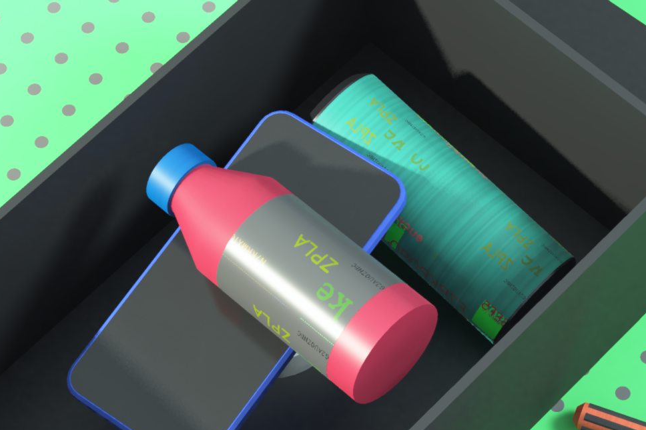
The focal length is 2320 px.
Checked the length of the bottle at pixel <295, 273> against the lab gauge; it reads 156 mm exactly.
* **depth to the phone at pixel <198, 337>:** 1115 mm
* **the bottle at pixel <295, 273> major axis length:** 156 mm
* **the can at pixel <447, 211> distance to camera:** 1139 mm
